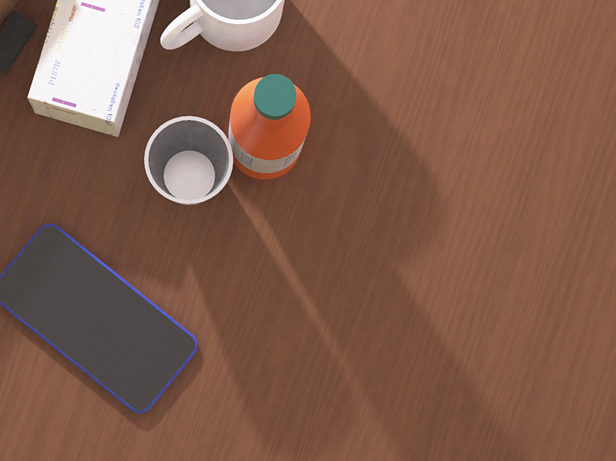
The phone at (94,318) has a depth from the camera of 159 centimetres.
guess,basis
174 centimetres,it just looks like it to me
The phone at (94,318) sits 159 centimetres from the camera.
